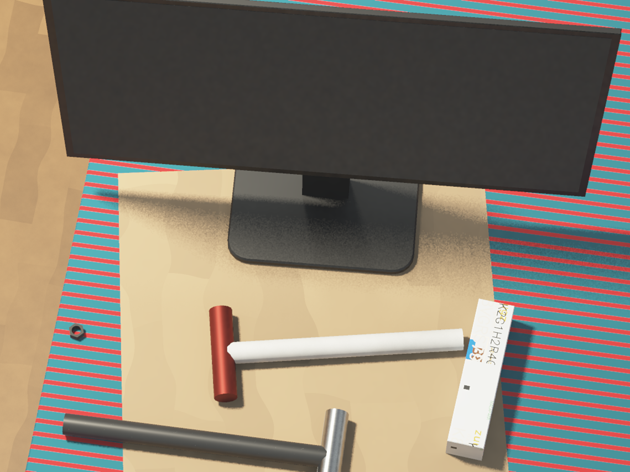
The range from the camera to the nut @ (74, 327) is 3.12 m.
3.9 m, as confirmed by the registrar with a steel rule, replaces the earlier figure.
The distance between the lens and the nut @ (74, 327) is 3.9 m.
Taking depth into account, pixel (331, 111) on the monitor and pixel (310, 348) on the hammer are 0.36 m apart.
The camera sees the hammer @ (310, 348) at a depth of 3.86 m.
